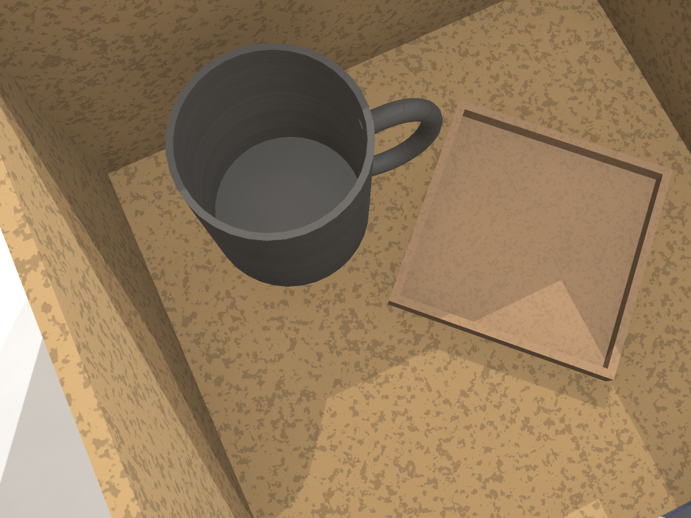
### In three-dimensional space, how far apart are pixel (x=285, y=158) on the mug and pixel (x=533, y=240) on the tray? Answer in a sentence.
They're about 13.6 centimeters apart.

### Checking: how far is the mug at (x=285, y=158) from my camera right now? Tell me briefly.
About 39.5 centimeters.

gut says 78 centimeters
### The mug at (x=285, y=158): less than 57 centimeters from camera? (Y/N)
Y.

